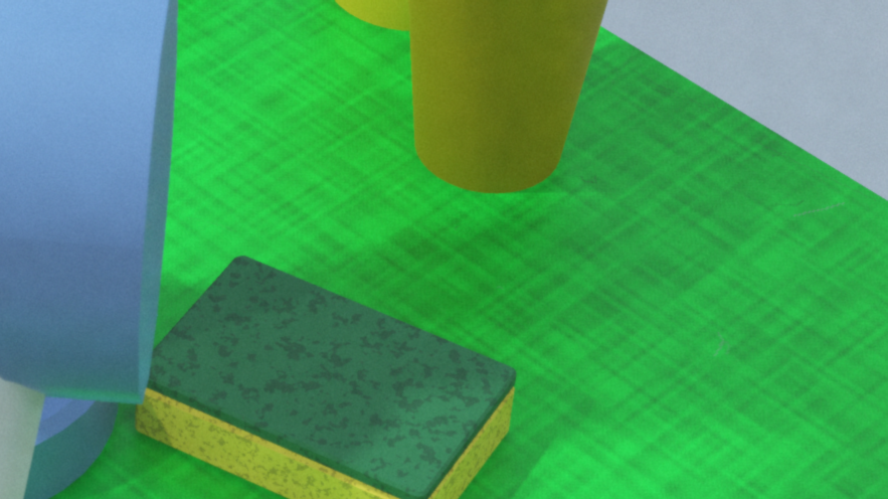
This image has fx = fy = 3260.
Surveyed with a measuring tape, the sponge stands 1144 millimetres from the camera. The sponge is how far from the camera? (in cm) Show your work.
Depth = 114.4 cm (your figure)
No estimate is needed, so the answer is 114.4 cm.
